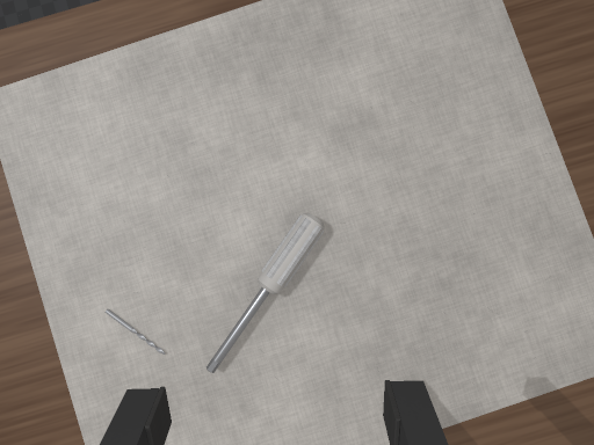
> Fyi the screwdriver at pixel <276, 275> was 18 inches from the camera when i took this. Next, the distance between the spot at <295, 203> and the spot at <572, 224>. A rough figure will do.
12 inches
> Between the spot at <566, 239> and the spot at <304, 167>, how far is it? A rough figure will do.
12 inches
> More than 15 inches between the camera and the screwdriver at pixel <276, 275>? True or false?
True
